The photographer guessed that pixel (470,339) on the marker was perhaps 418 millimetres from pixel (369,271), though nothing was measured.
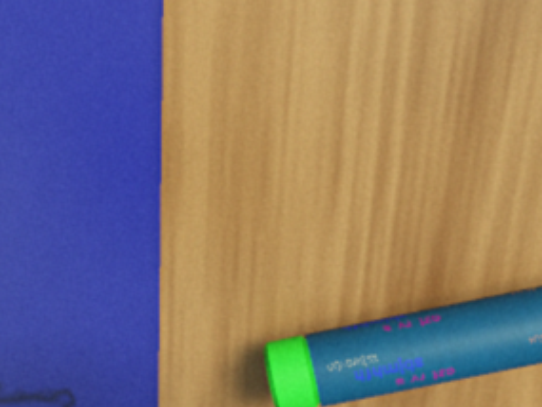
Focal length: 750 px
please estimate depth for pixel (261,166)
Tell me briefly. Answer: Close to 146 millimetres.
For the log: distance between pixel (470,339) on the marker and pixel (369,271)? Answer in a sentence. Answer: They're about 23 millimetres apart.
